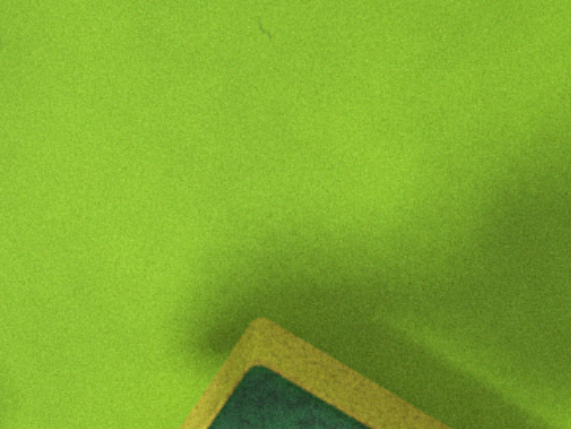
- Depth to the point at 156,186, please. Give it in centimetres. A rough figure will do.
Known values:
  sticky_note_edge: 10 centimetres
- 18 centimetres
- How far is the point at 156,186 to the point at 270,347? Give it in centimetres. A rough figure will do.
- 5 centimetres
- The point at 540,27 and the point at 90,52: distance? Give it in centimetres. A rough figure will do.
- 10 centimetres
